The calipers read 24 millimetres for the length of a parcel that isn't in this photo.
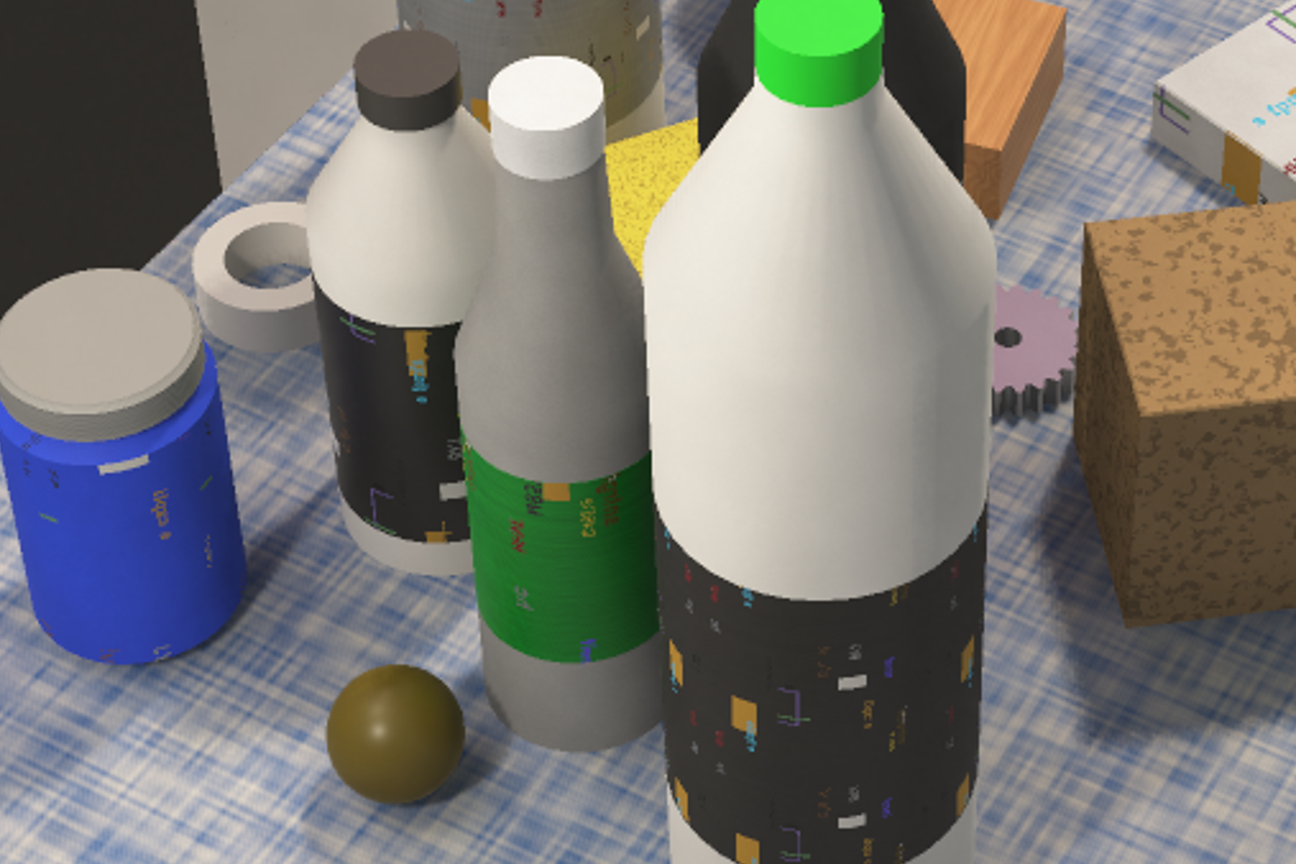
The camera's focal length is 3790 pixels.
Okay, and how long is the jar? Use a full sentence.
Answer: Along its longest axis, the jar measures 121 millimetres.
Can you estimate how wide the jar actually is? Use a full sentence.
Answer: Width-wise, the jar comes in at 63 millimetres.
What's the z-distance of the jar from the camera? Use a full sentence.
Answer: The depth of the jar is 1075 millimetres.
